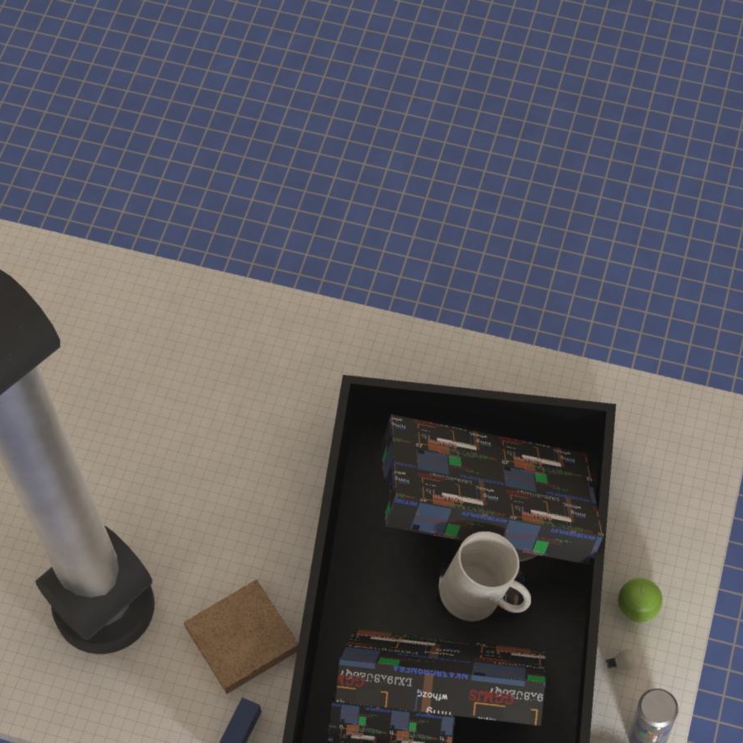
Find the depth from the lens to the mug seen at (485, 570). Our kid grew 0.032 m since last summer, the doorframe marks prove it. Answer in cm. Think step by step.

True size ≈ 11.1 cm
Edge pixels: (440, 583), (519, 568)
Apparent size = √((519 - 440)² + (583 - 568)²) = 80 px
Focal length ≈ 1780 px
Distance from the camera = focal length × true size / apparent size = 1780 × 11.1 / 80 = 247.0 cm
